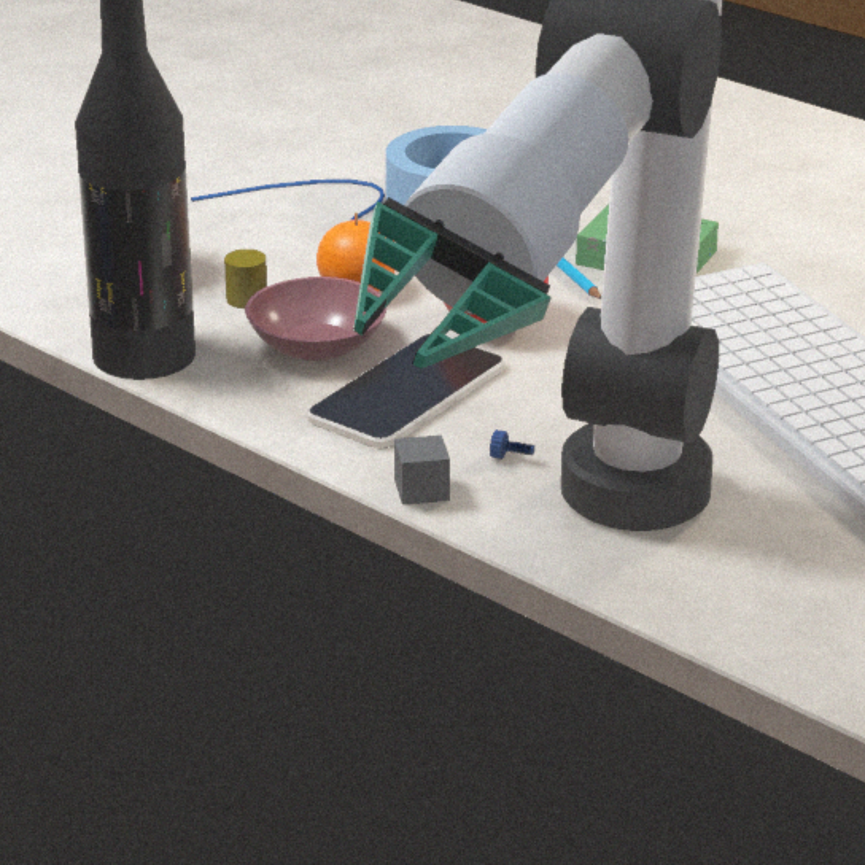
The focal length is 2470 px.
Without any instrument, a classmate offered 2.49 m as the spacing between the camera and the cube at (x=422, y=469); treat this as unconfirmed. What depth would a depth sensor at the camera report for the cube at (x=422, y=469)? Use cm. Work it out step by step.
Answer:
Physical size ≈ 3.7 cm
Endpoints: (394, 472), (449, 467)
Size in pixels = sqrt((449 - 394)^2 + (472 - 467)^2) = 55 px
Distance = focal length * physical size / size in pixels = 2470 * 3.7 / 55 = 166.2 cm
